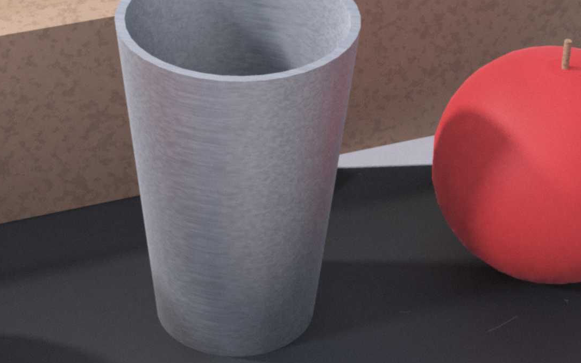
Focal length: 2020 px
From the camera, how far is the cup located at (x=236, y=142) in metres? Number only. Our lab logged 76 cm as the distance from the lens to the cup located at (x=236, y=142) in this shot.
0.76

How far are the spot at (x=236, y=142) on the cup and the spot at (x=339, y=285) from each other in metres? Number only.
0.135

